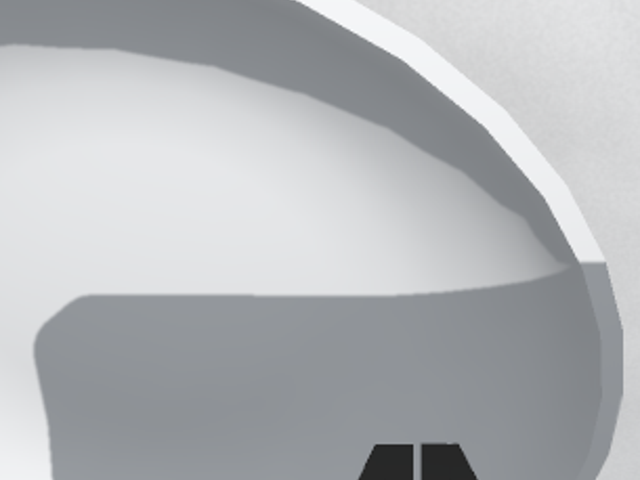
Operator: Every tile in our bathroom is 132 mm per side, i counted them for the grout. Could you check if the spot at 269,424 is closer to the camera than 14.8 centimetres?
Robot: no
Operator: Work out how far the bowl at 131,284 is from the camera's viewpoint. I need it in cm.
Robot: That's 15.6 centimetres.
